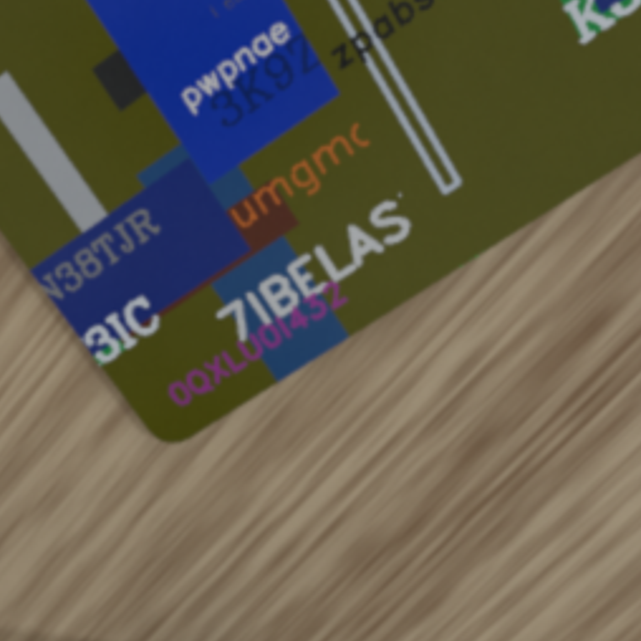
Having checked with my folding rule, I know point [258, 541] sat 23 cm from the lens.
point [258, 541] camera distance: 23 cm
